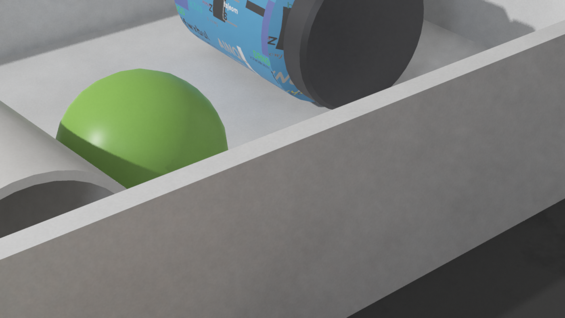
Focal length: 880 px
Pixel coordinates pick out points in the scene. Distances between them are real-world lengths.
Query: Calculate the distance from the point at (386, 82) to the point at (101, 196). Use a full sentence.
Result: The point at (386, 82) and the point at (101, 196) are 6.7 inches apart.
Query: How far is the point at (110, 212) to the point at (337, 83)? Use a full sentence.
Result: The direct distance between the point at (110, 212) and the point at (337, 83) works out to 7.2 inches.
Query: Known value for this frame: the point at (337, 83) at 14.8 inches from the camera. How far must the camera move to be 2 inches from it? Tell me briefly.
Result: It works out to 12.8 inches.
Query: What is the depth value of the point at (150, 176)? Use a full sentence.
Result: The distance from the camera to the point at (150, 176) is 11.1 inches.
